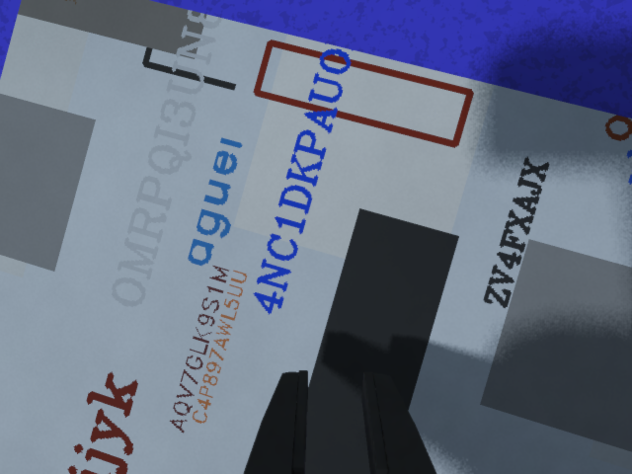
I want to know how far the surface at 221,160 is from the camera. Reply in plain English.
The camera is separated from the surface at 221,160 by 0.132 meters.
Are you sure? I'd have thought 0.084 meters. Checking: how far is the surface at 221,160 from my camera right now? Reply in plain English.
The scene depth at the surface at 221,160 is 0.132 meters.
